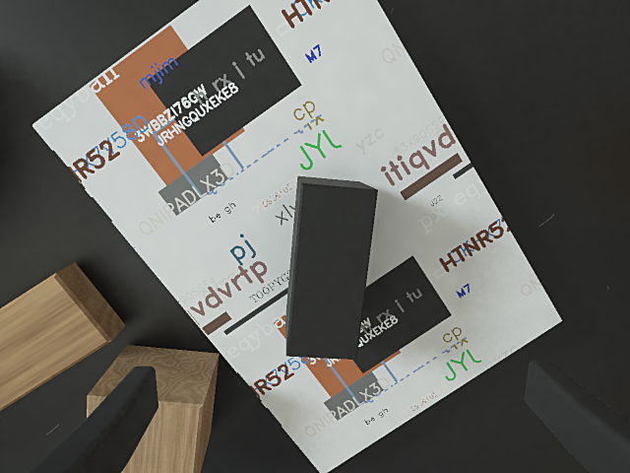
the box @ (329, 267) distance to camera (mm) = 153
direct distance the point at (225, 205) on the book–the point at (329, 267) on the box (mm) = 60
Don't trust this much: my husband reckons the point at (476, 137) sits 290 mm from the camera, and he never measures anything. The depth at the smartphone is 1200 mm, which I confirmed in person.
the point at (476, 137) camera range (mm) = 205
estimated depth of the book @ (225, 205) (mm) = 184
